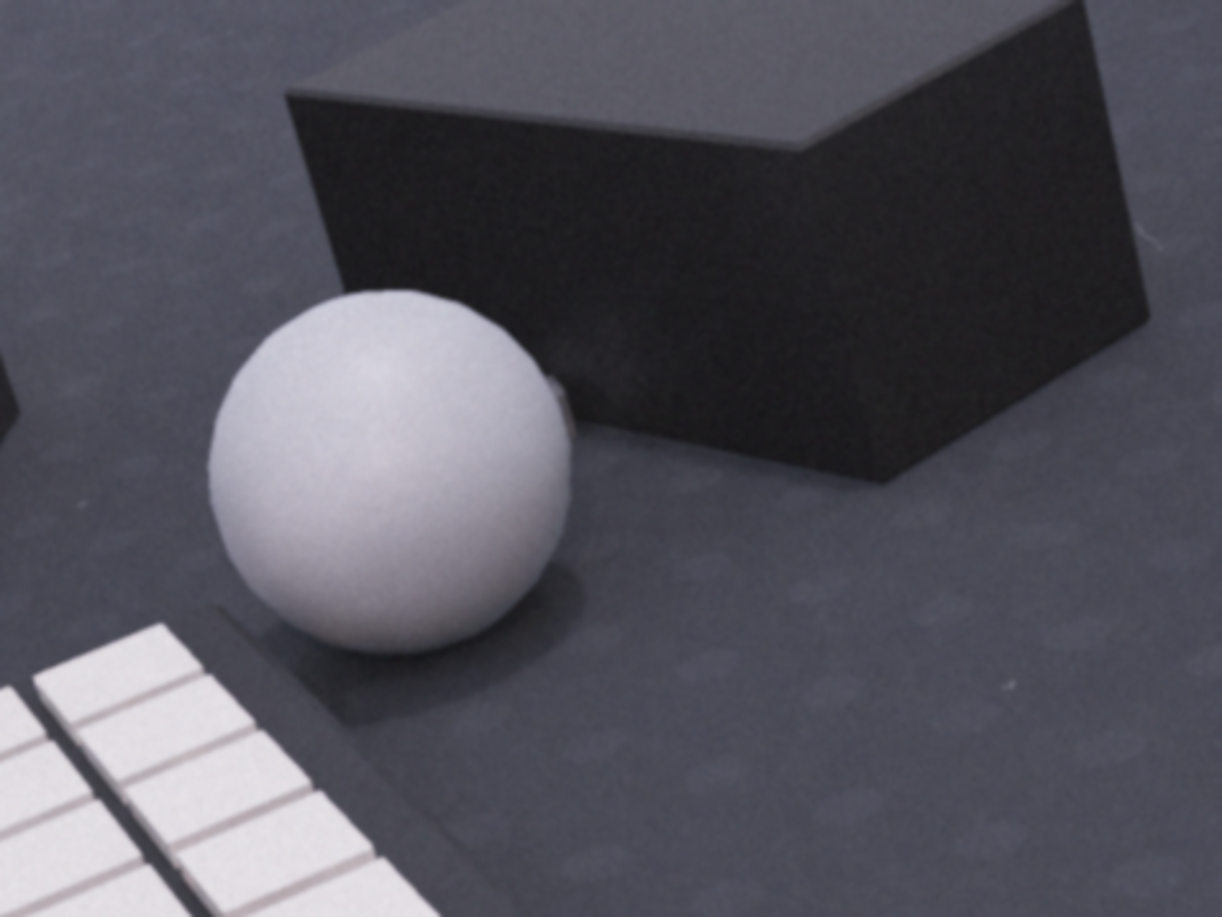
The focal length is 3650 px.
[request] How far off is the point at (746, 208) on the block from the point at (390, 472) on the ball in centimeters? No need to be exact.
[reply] 6 centimetres
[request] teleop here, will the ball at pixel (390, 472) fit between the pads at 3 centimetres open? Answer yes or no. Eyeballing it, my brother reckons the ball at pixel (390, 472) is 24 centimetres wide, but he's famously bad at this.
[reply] no
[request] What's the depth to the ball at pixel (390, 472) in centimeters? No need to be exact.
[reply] 41 centimetres
